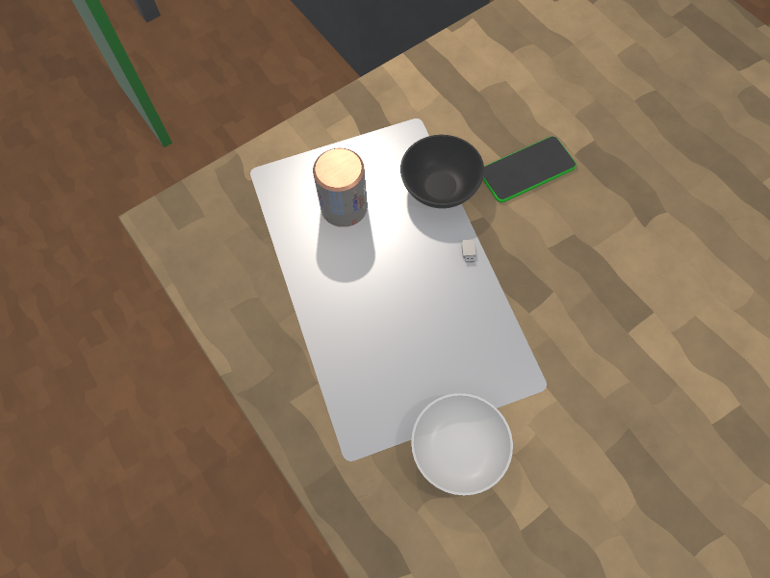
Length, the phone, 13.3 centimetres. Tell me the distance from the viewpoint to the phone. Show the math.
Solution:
Actual size = 13.3 cm (your figure)
Opposite edges: (488, 186), (566, 150)
Apparent size = √((566 - 488)² + (186 - 150)²) = 86 px
Focal length ≈ 670 px
Depth = focal length × actual size / apparent size = 670 × 13.3 / 86 = 103.6 cm
